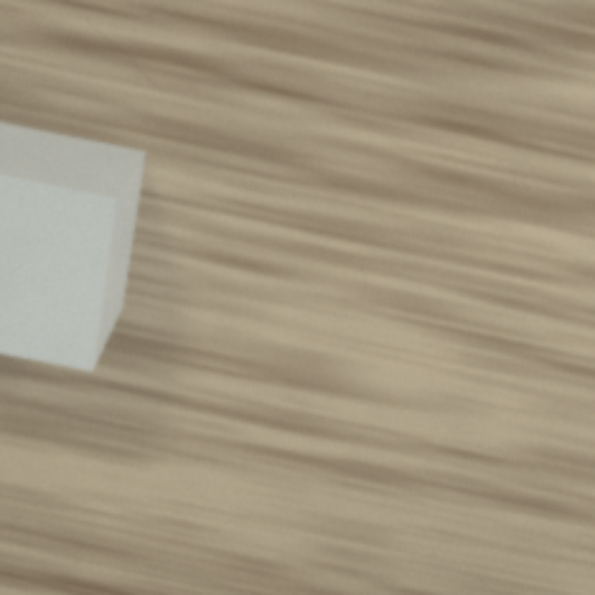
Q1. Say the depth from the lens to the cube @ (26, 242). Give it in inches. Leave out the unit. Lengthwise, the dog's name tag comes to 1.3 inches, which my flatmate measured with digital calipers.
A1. 10.6

